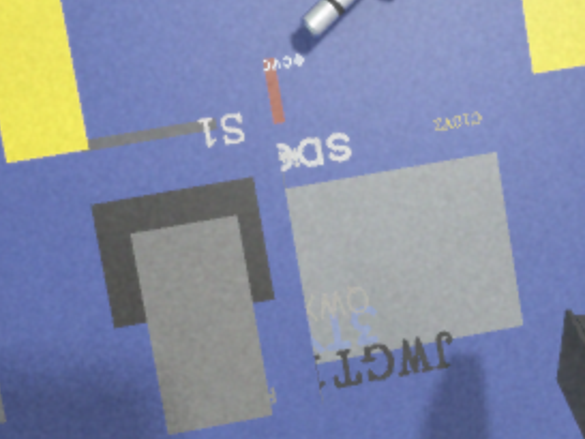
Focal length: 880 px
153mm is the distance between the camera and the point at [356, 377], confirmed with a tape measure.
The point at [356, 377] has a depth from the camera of 153mm.
